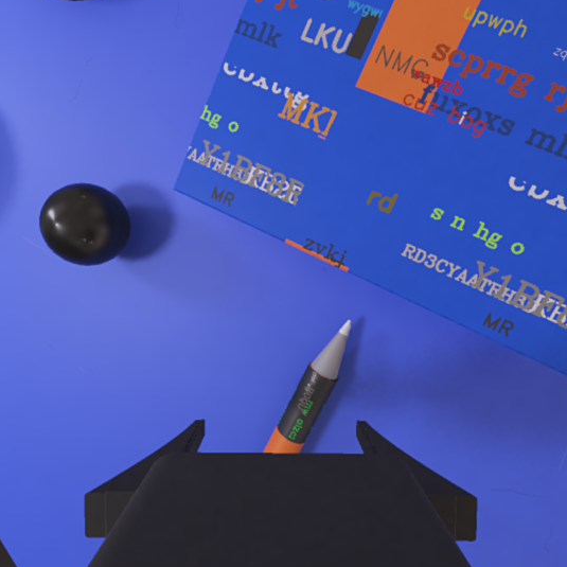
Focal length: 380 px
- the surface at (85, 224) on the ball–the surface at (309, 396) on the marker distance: 13.6 cm.
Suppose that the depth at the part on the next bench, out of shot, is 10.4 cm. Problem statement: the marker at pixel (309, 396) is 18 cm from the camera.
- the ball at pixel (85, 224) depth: 17.3 cm.
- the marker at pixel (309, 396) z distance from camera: 18 cm.
